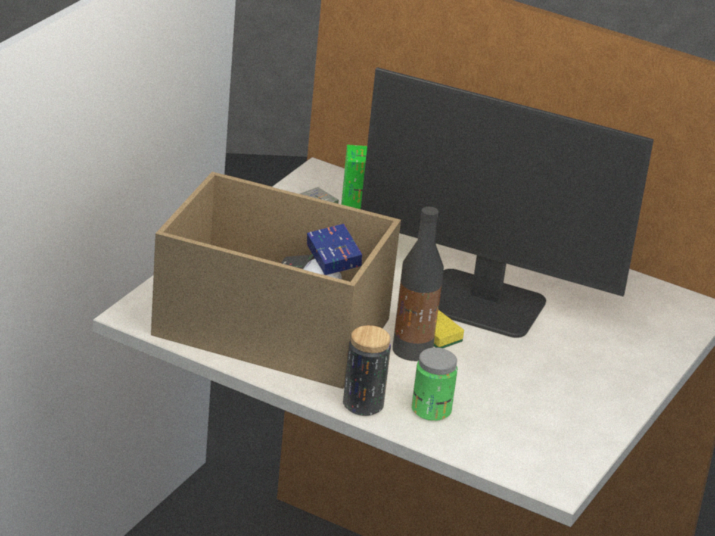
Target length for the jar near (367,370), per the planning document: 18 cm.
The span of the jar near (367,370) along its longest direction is 16 cm.
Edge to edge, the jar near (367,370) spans 7 cm.
